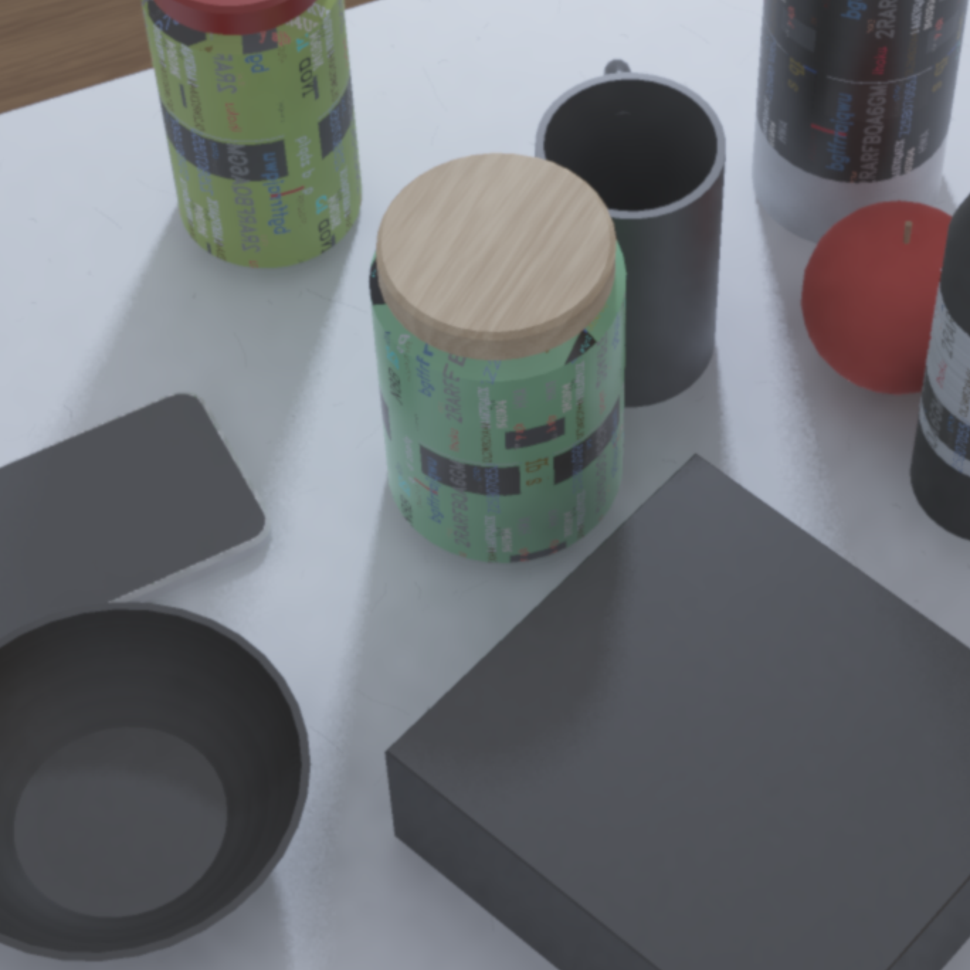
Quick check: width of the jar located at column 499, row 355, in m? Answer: 0.084 m
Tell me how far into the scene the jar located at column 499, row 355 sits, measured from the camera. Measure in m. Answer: 0.958 m
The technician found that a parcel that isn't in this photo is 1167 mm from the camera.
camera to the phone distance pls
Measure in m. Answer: 1.054 m
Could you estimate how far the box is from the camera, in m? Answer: 0.943 m
